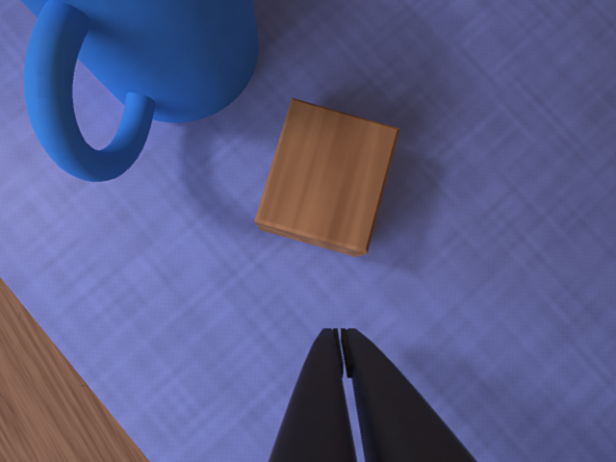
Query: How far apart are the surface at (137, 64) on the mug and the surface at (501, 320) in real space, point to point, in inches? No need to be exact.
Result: It's about 6 inches.
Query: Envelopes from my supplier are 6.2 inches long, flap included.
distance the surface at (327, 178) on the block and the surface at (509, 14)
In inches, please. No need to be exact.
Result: About 5 inches.
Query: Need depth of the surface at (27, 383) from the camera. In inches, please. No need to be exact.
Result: Looks like 6 inches.
